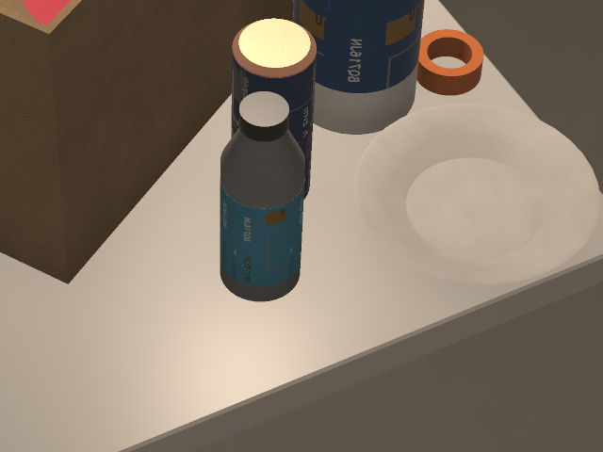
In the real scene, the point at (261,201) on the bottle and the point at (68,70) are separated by 0.5 feet, point to point.
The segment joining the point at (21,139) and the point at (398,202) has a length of 0.9 feet.
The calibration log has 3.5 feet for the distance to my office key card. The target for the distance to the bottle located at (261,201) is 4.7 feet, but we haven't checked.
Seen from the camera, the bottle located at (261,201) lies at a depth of 4.3 feet.
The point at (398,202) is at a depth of 4.7 feet.
